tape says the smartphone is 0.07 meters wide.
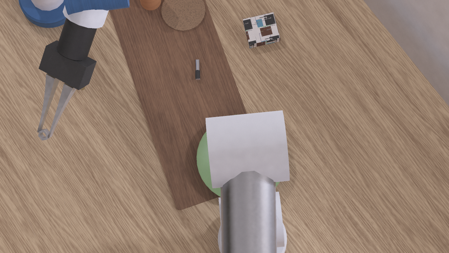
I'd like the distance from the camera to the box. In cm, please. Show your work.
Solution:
Real size ~ 6.8 cm
Edges: (246, 33), (277, 26)
Size in the image = sqrt((277 - 246)**2 + (33 - 26)**2) = 32 px
Focal length ~ 1250 px
Depth = focal length * real size / size in the image = 1250 * 6.8 / 32 = 265.6 cm
